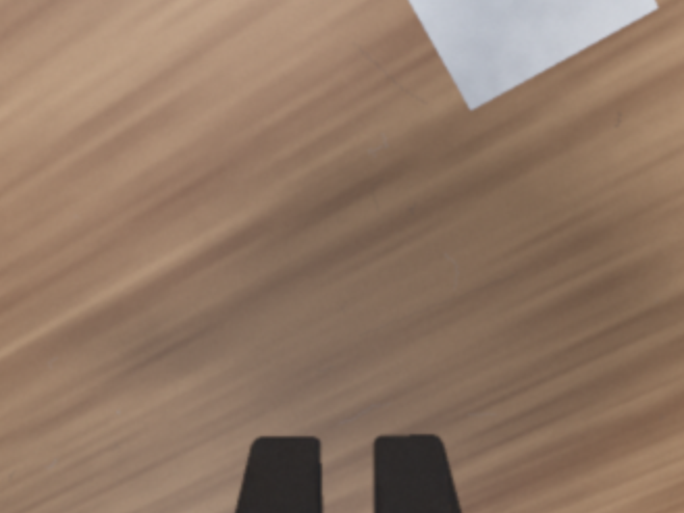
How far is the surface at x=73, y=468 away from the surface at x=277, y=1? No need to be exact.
Approximately 11 cm.

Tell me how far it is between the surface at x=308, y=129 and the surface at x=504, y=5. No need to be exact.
Approximately 5 cm.

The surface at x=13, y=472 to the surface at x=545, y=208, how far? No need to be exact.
Approximately 13 cm.

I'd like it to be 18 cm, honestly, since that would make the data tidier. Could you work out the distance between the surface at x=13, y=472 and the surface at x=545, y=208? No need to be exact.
Approximately 13 cm.

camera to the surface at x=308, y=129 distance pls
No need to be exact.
Approximately 15 cm.

